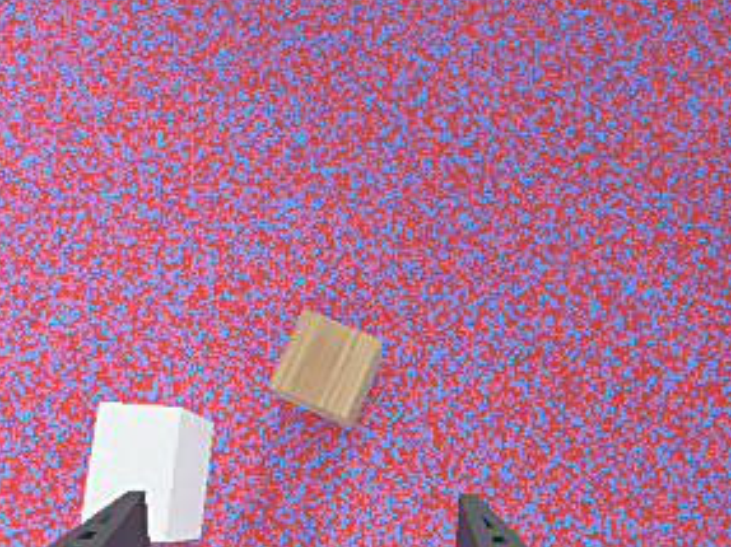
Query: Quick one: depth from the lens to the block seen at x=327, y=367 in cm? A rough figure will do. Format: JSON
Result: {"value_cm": 25}
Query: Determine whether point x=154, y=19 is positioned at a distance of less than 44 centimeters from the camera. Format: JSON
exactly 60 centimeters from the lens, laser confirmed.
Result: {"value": false}
